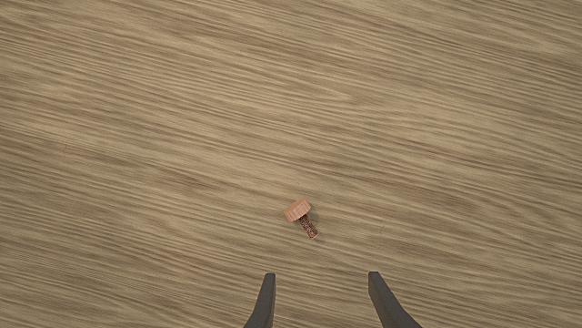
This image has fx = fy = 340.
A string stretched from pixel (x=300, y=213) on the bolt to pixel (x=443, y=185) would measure 4.3 inches.
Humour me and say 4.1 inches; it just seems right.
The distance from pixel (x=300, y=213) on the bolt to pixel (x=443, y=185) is 4.3 inches.
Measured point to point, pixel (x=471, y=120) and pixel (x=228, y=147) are 7 inches apart.
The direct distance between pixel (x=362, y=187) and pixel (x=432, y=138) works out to 2.4 inches.
